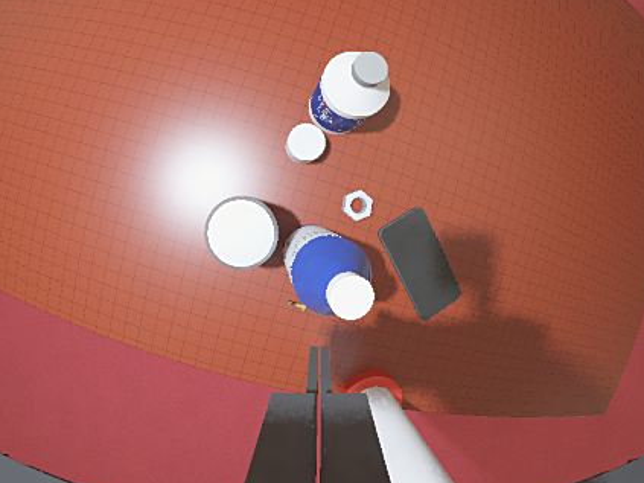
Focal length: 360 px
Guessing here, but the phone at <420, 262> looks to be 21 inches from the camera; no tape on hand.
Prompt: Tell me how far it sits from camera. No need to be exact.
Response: About 18 inches.

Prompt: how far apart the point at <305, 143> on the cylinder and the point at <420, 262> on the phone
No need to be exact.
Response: About 8 inches.

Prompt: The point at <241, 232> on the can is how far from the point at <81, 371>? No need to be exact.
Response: About 55 inches.

